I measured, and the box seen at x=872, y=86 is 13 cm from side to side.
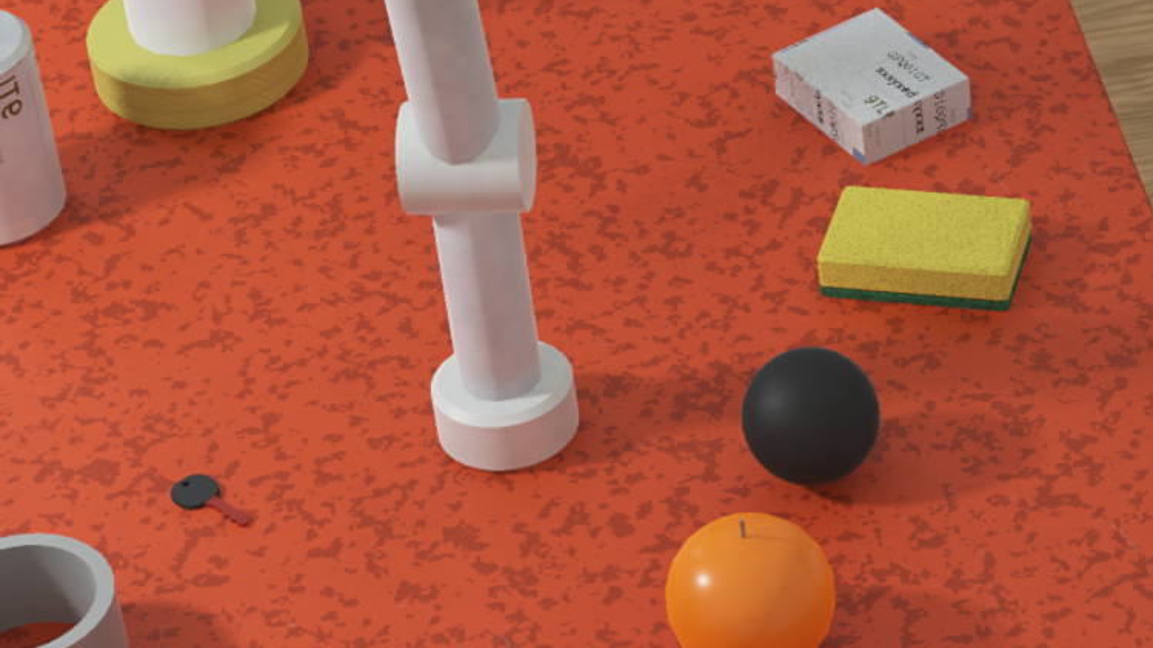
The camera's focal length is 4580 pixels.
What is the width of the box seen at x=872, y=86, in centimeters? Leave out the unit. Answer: 13
